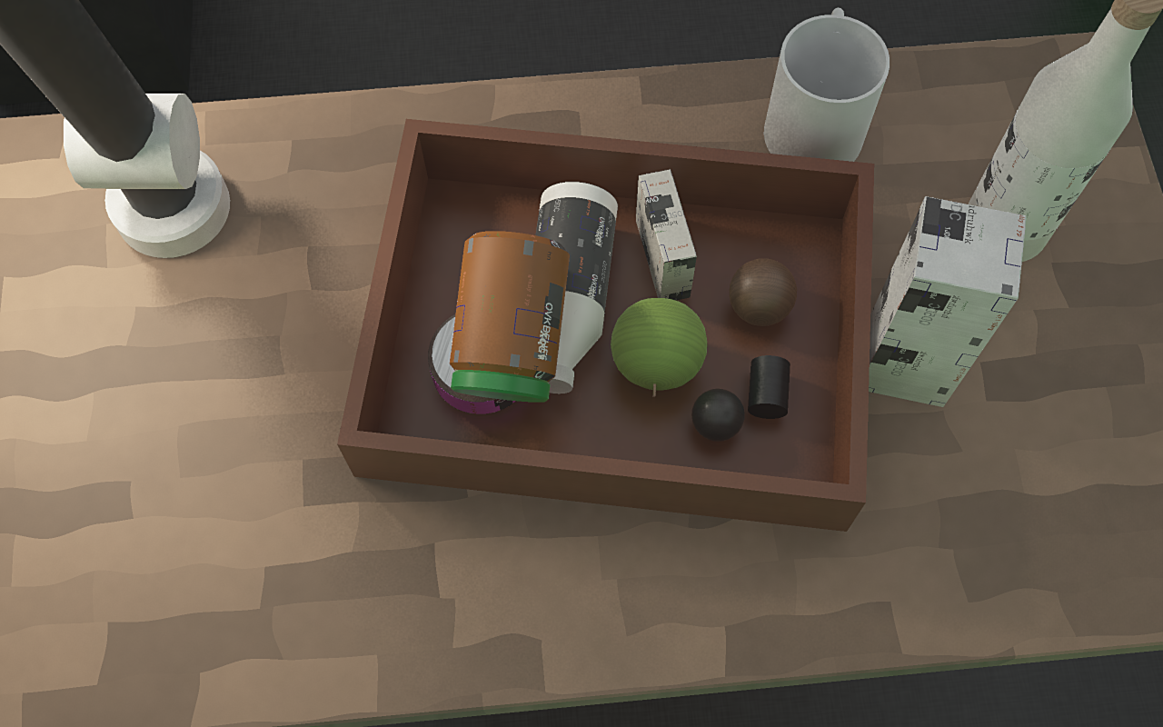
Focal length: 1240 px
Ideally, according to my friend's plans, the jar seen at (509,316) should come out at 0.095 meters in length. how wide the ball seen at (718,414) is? Probably around 0.042 meters.
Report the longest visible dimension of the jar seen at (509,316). It's 0.124 meters long.
